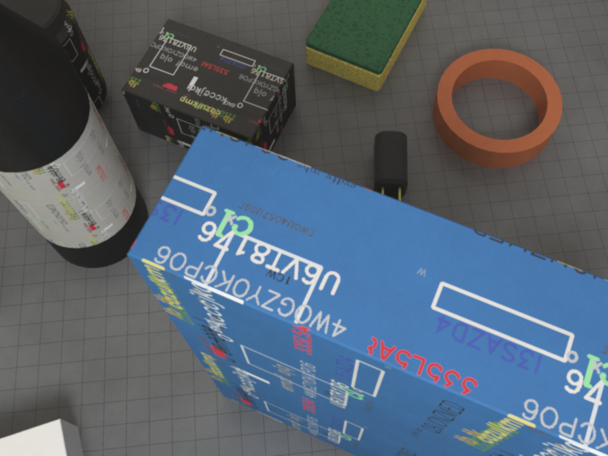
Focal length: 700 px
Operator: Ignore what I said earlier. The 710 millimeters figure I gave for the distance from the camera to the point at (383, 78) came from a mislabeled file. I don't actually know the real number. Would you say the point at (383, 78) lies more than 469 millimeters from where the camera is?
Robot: Yes.
